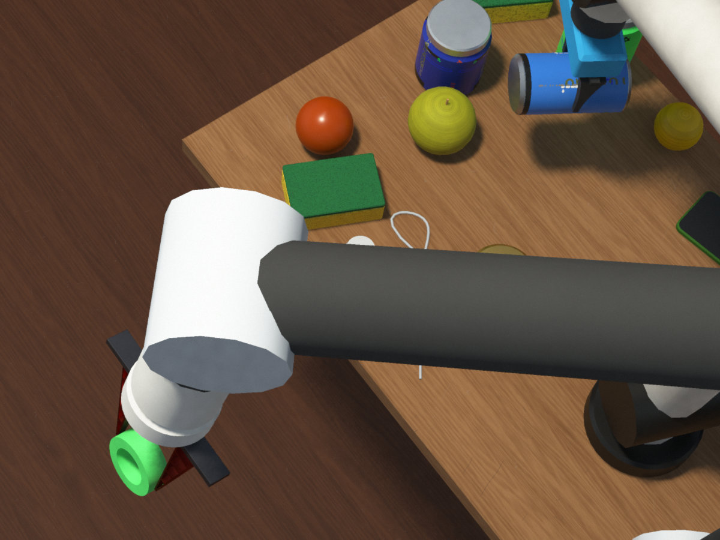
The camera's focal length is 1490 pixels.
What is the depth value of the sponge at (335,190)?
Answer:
166 centimeters.
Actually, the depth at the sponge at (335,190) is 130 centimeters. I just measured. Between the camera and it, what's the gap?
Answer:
130 centimeters.
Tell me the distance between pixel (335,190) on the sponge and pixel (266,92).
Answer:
13 centimeters.
